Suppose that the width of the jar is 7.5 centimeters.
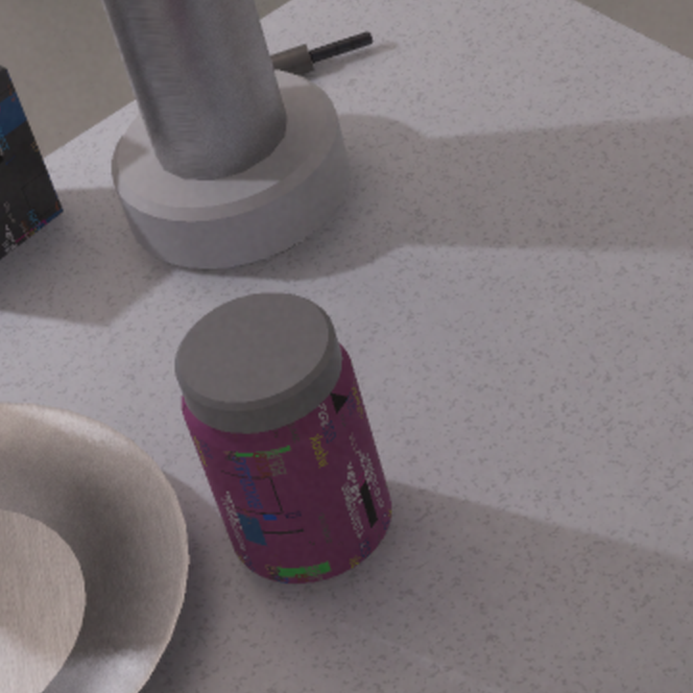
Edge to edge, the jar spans 7.5 centimeters.
